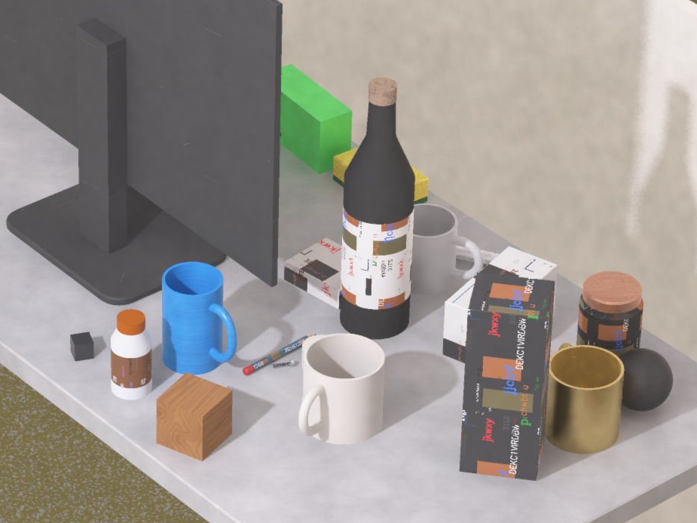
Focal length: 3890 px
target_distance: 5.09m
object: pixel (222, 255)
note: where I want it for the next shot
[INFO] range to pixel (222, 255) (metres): 4.33
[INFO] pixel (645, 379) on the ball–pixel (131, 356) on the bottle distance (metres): 0.54
